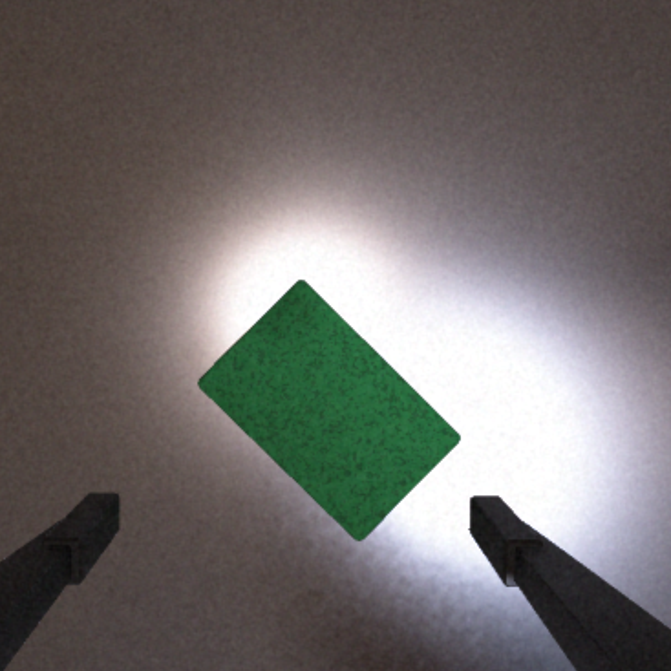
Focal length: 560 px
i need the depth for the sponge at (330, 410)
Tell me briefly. Estimated at 9.6 inches.
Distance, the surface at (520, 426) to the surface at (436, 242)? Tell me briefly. Around 4.1 inches.
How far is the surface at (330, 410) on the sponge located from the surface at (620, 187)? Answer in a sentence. My estimate is 7.3 inches.
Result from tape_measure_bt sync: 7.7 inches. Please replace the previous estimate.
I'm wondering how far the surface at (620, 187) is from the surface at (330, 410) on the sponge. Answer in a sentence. It comes to 7.7 inches.
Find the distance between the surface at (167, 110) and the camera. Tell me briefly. 11.1 inches from the camera.
